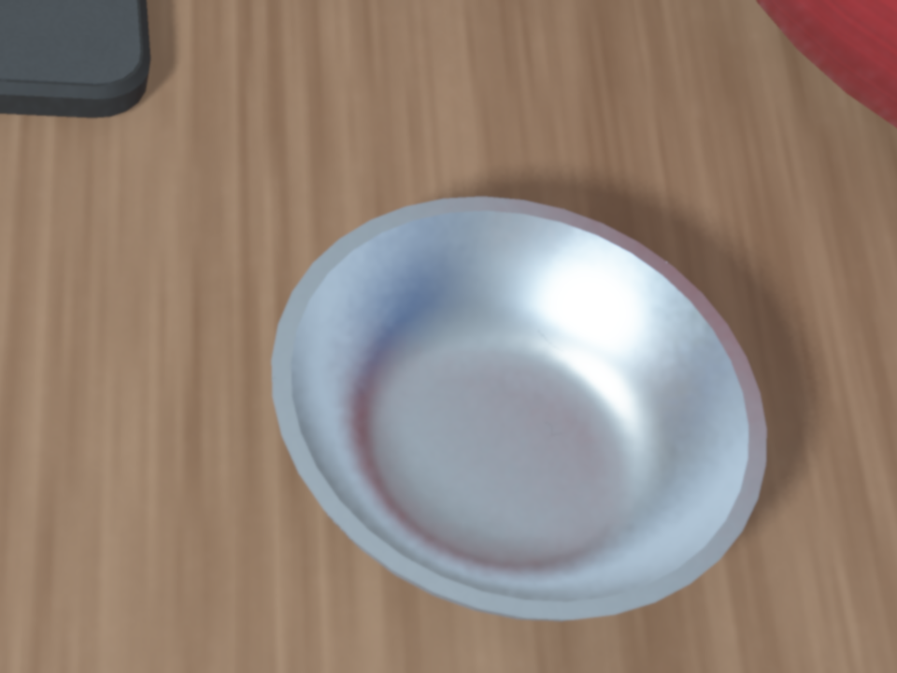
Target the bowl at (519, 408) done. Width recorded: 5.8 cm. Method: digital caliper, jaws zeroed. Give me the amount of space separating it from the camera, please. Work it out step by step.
True size ≈ 5.8 cm, as given
Endpoints: (290, 295), (745, 523)
Size in the image = √((745 - 290)² + (523 - 295)²) = 509 px
Focal length ≈ 2260 px
Distance from the camera = focal length · true size / size in the image = 2260 · 5.8 / 509 = 25.8 cm
